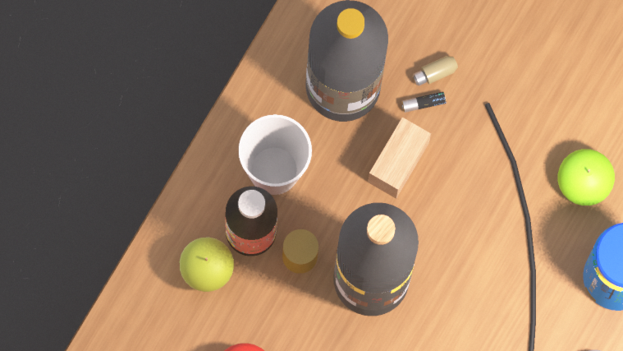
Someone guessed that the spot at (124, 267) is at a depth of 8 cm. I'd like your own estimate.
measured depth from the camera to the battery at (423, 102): 472 cm.
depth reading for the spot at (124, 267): 469 cm.
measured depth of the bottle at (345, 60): 448 cm.
